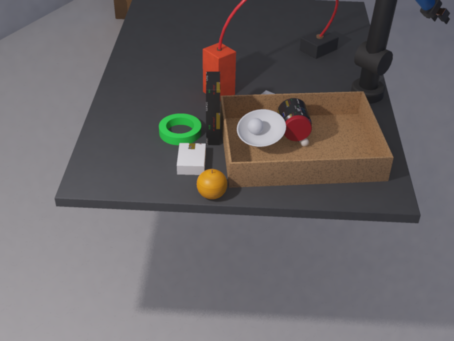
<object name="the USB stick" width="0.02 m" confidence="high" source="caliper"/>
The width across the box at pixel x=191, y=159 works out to 0.07 m.
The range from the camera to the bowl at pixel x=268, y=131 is 1.68 m.
